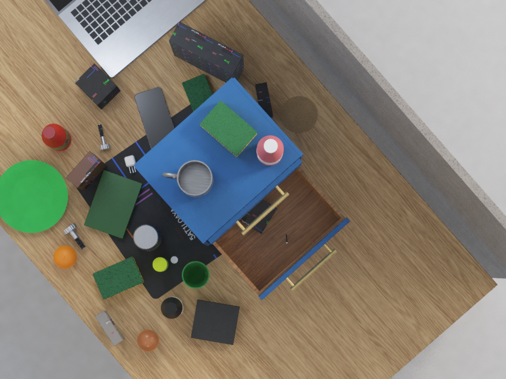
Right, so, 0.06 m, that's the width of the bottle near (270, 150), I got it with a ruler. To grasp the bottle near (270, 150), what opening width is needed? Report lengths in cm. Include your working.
True size = 6.0 cm (from the question)
Answer: 6.0 cm
